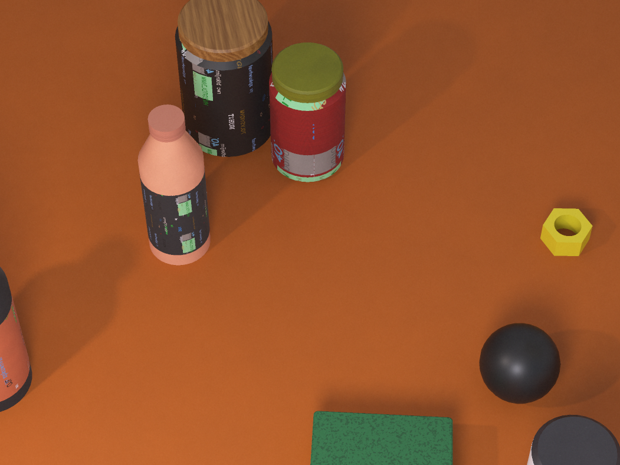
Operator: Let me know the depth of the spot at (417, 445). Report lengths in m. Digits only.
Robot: 1.21
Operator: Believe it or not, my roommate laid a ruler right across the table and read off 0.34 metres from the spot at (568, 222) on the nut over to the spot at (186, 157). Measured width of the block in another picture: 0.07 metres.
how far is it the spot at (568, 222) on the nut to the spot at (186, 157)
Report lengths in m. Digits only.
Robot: 0.34
